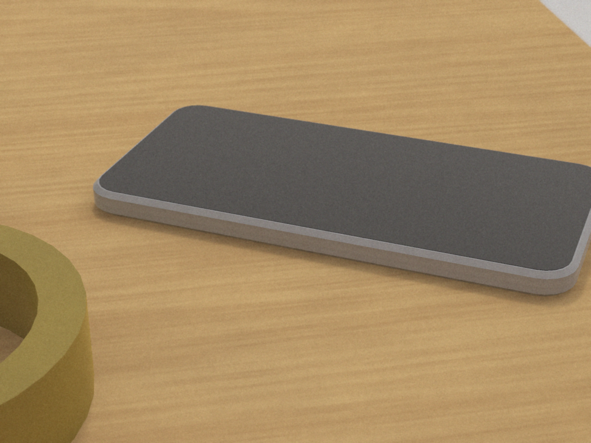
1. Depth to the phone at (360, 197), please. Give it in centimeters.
It's 37.5 cm away.
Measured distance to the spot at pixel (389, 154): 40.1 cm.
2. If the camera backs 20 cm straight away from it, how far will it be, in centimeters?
That would be 60.1 cm.
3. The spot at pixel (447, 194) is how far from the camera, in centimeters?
That's 37.7 cm.
